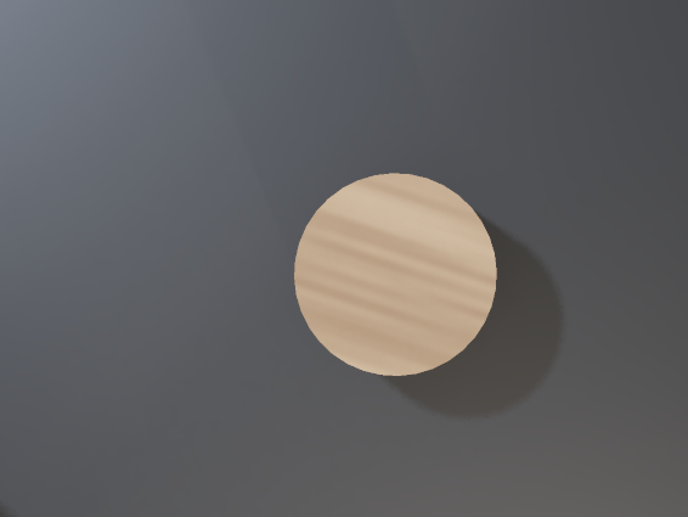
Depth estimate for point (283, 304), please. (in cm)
49.6 cm
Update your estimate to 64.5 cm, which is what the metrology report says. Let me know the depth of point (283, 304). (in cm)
64.5 cm
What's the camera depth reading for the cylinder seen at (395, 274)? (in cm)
59.2 cm
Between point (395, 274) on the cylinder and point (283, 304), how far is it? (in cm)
6.1 cm
